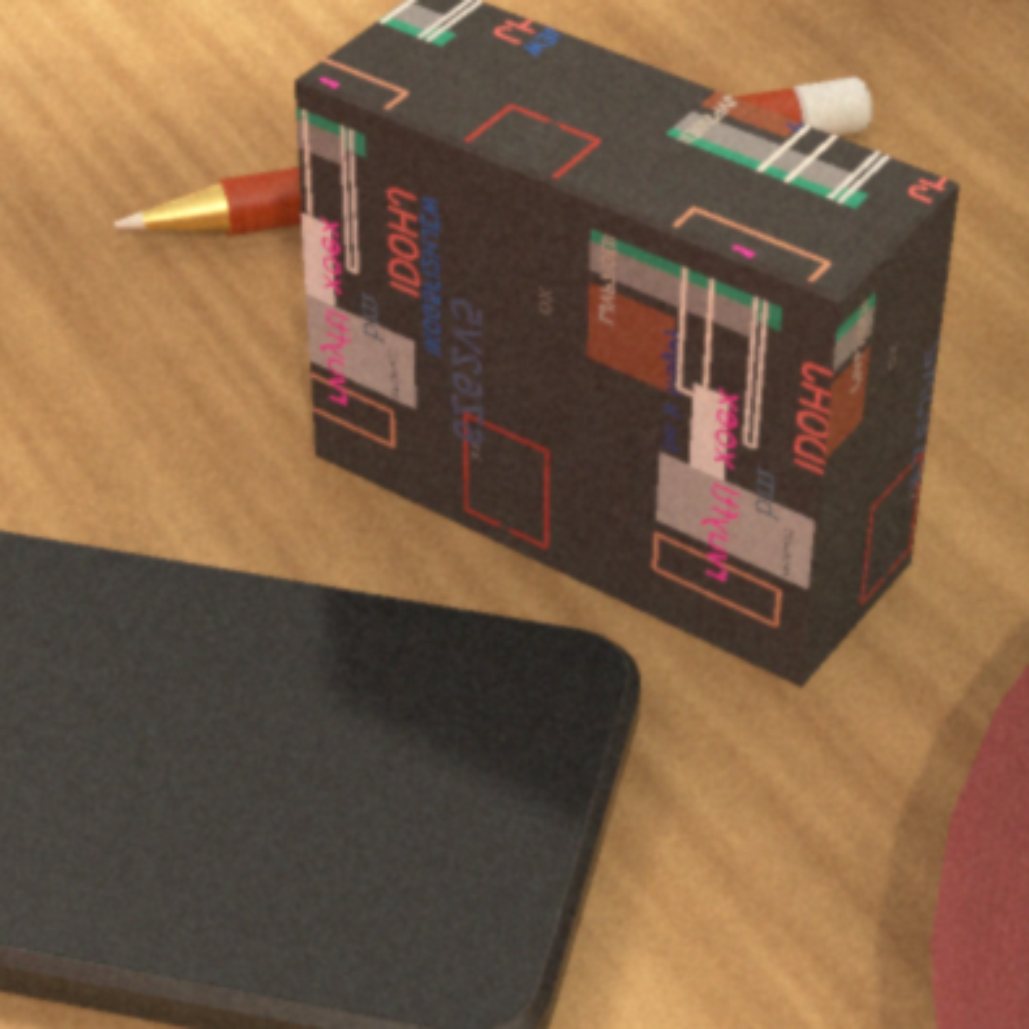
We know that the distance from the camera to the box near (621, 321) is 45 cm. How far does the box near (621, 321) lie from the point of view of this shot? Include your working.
Distance: about 45.0 cm, as given
So the depth is 45.0 cm.
